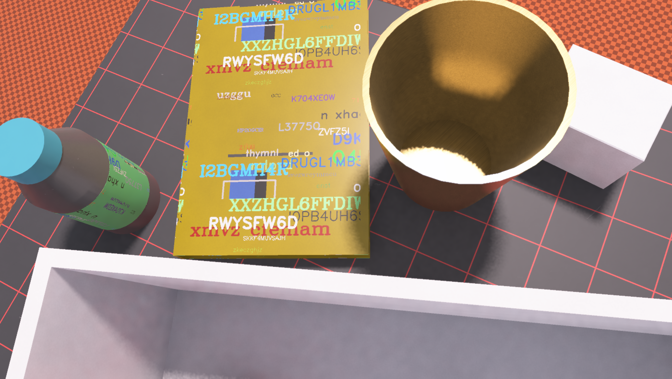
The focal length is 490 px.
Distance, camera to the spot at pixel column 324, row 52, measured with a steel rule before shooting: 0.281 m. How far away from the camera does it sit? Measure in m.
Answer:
0.281 m.
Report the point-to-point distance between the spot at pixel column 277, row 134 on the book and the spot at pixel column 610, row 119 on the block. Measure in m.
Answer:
0.164 m.
